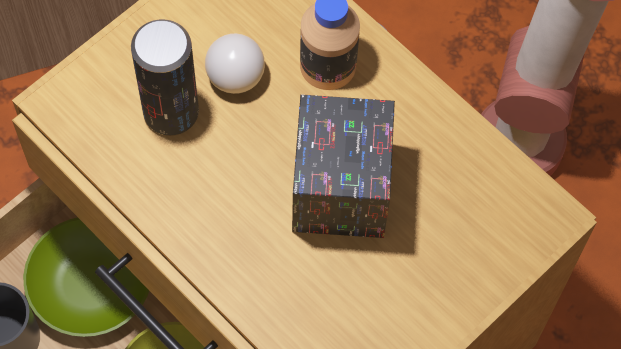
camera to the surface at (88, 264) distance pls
1.61 m
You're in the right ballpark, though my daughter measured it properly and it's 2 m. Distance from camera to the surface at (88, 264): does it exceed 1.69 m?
Yes
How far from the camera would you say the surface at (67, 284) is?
1.99 m
